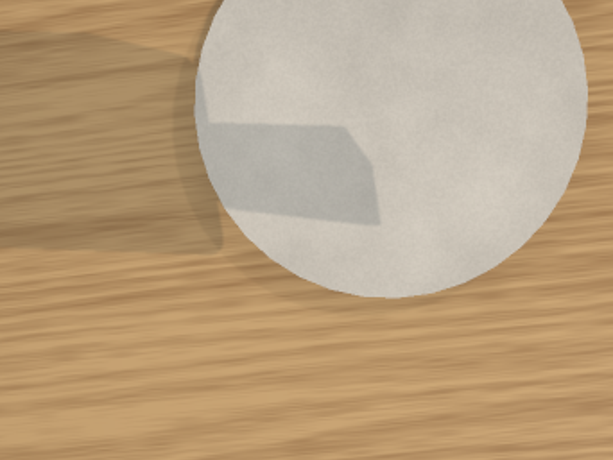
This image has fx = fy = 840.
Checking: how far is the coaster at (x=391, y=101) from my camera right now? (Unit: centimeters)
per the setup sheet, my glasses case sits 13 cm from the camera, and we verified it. 21.8
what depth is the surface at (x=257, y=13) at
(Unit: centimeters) 22.1
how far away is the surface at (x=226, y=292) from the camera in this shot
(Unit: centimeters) 22.3
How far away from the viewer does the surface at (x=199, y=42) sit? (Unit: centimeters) 22.6
